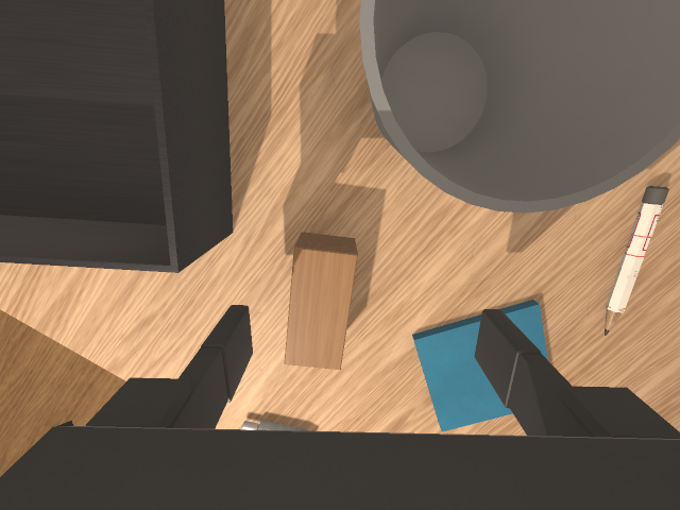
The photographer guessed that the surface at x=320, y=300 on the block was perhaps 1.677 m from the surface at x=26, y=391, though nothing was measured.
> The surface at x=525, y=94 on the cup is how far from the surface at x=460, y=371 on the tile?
0.161 m.
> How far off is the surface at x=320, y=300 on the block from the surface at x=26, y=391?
1.772 m.
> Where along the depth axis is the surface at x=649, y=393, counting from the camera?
0.218 m.
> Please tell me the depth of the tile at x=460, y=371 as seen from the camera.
0.203 m.
